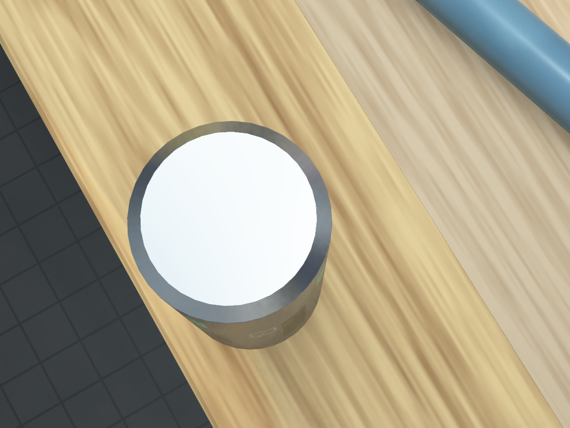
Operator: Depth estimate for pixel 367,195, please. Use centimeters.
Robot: 40.9 cm
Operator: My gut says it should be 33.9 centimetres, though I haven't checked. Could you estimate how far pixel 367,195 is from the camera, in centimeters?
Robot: 40.9 cm
